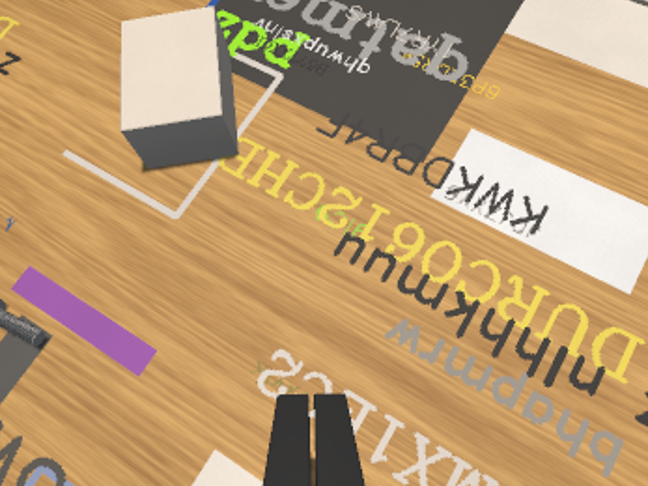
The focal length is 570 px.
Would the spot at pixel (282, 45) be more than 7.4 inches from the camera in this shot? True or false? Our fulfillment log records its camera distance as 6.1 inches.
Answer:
false
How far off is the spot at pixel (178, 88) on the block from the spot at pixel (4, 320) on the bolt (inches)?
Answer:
approximately 2.6 inches
